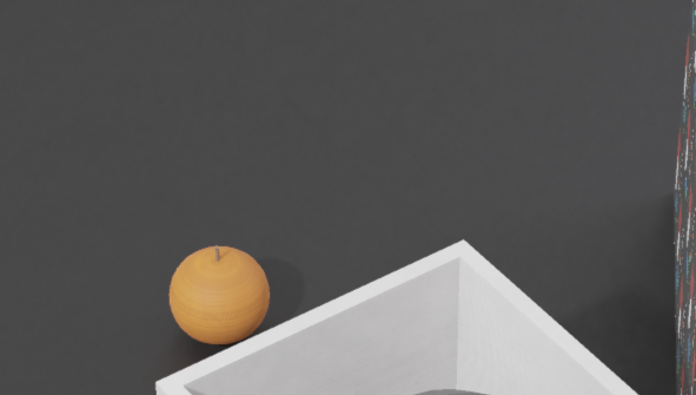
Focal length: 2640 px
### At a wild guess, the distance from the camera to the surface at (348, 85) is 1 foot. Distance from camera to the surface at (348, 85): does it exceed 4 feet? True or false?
True.

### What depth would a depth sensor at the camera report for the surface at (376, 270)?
5.6 feet.

